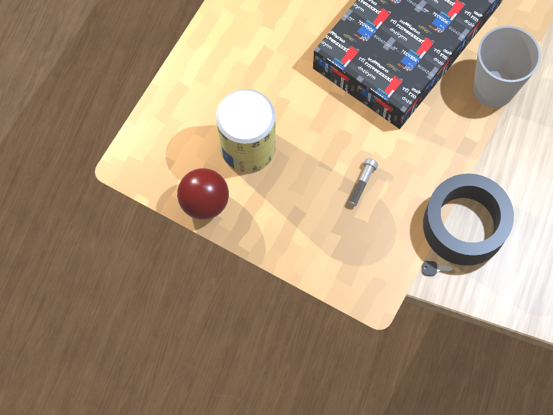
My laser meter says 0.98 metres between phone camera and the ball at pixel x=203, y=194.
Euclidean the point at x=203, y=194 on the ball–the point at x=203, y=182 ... 0.01 metres
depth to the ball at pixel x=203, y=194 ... 0.98 metres
